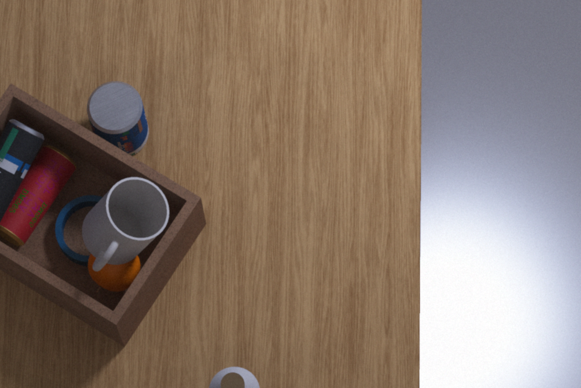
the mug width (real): 0.08 metres
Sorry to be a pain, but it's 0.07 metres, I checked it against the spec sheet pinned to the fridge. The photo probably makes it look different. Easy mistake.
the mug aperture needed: 0.07 metres
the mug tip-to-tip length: 0.11 metres
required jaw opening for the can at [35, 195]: 0.04 metres
